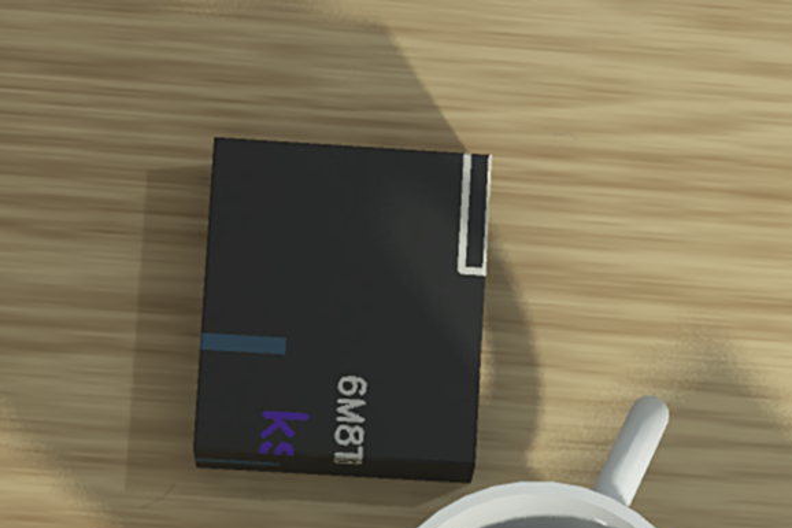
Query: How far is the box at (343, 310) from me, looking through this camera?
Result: 0.971m.
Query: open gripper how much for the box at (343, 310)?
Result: 0.073m.
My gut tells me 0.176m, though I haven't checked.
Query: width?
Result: 0.073m.
